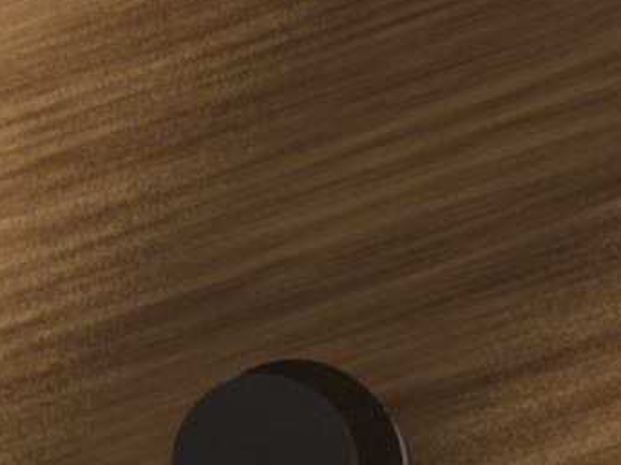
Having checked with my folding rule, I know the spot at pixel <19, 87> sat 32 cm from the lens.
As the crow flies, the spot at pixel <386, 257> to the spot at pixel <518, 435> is 6.6 cm.
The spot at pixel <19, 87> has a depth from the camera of 32 cm.
